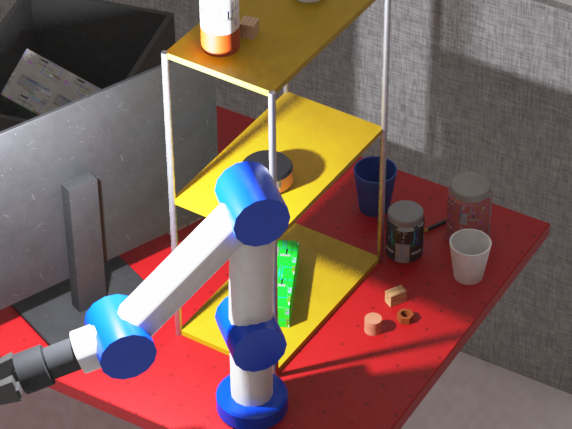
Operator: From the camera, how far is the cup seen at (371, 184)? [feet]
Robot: 12.5 ft
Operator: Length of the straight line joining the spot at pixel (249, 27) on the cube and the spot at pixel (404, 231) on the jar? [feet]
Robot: 2 ft
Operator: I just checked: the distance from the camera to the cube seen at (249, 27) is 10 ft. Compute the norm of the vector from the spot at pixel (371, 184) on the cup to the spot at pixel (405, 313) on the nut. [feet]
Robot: 0.8 ft
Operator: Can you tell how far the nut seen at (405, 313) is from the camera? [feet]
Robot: 11.2 ft
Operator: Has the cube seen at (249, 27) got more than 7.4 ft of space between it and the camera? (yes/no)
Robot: yes
